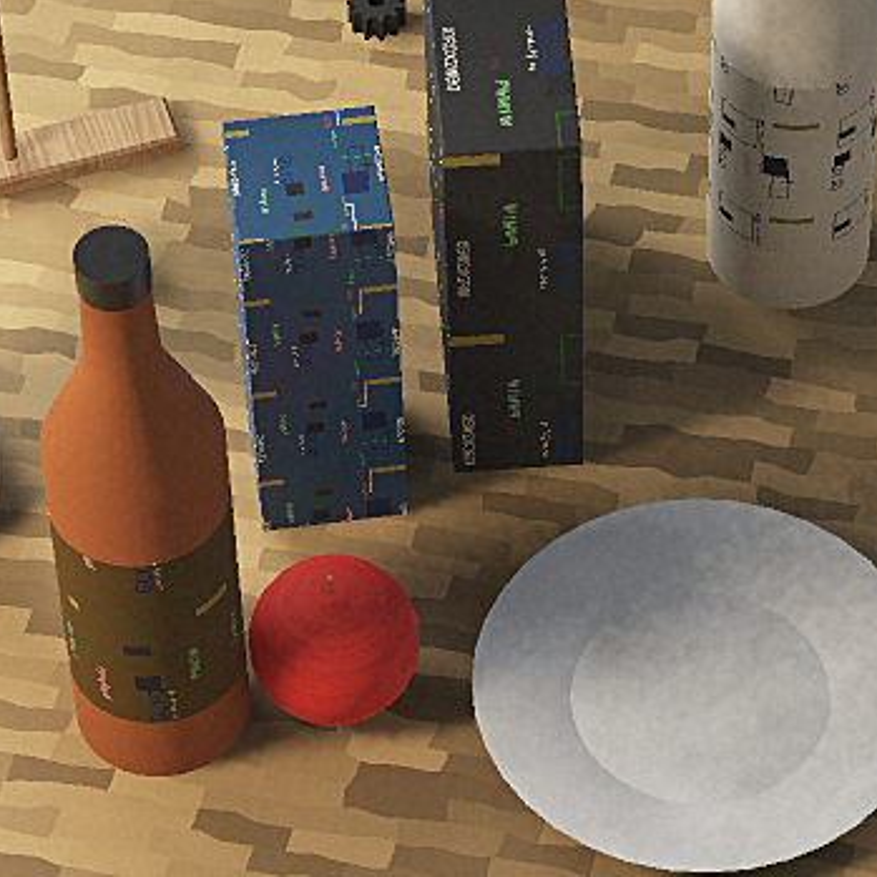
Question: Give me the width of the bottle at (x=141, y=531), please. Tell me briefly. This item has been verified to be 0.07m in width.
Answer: 0.07m

